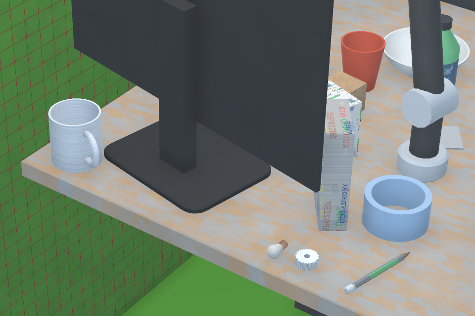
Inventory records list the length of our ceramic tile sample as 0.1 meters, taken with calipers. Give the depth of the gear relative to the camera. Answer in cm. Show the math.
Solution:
Actual size ≈ 3.1 cm
Edge pixels: (295, 259), (318, 259)
Apparent size = 318 - 295 = 23 px
Focal length ≈ 1260 px
Distance = focal length · actual size / apparent size = 1260 · 3.1 / 23 = 169.8 cm
